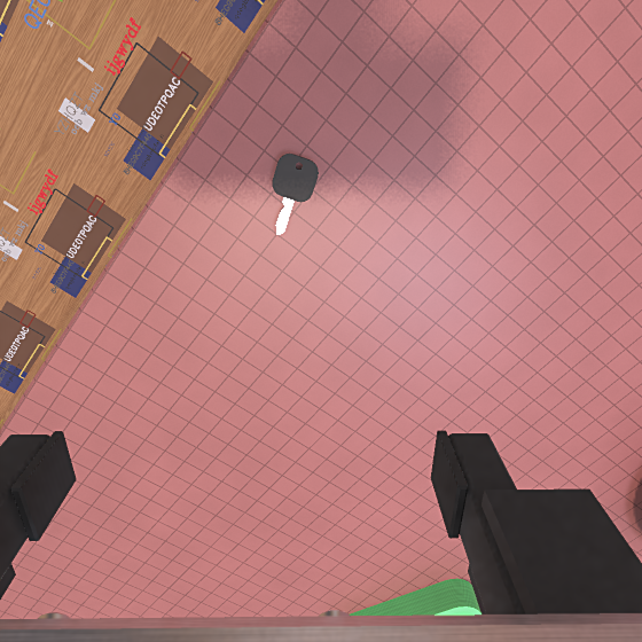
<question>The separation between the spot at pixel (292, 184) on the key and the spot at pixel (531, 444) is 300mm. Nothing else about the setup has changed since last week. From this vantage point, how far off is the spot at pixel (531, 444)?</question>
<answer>It's 415mm away.</answer>
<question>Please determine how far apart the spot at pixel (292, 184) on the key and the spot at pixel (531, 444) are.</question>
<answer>Straight line: 300mm.</answer>
